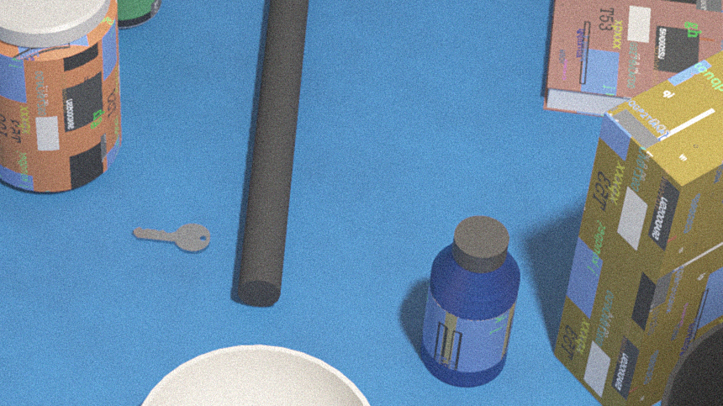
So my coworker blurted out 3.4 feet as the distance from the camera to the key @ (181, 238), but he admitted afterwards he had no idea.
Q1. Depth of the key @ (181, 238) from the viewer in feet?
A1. That's 4.5 feet.

